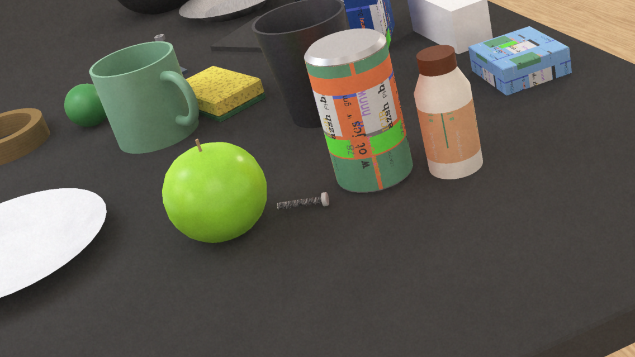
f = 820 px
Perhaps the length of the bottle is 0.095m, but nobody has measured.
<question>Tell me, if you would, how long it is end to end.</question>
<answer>Approx. 0.108m</answer>
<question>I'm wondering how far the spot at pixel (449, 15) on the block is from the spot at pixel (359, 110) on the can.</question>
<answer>Approx. 0.283m</answer>
